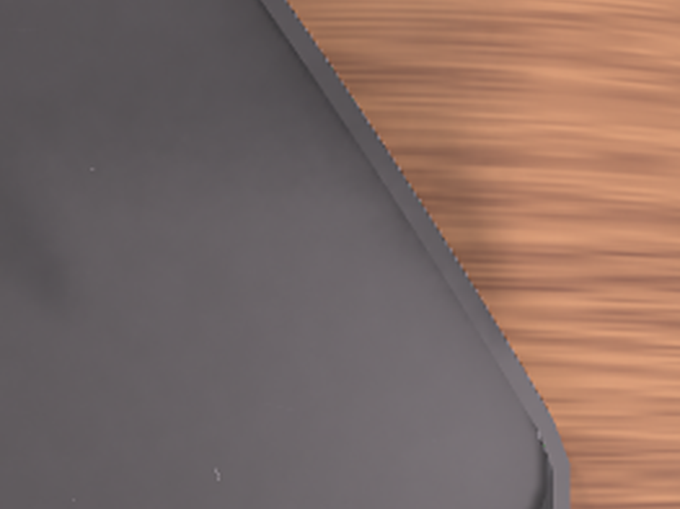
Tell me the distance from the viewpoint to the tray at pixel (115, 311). 8.1 inches
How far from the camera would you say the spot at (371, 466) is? 8.2 inches
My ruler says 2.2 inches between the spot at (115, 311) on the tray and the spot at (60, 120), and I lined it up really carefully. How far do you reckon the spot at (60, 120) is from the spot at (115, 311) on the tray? 2.2 inches
